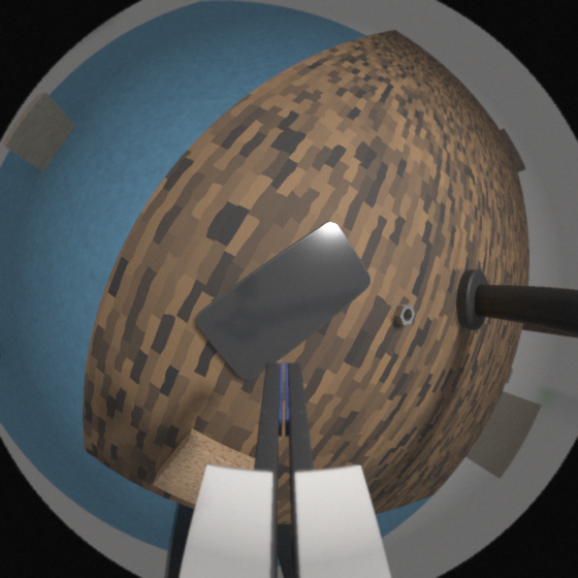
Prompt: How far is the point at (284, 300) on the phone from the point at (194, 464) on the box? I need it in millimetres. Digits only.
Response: 180

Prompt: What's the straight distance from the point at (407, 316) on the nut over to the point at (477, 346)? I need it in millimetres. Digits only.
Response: 220

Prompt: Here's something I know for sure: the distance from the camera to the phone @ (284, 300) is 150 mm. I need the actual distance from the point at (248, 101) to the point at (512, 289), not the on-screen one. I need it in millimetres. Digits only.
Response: 371

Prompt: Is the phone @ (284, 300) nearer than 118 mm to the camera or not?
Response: Nope

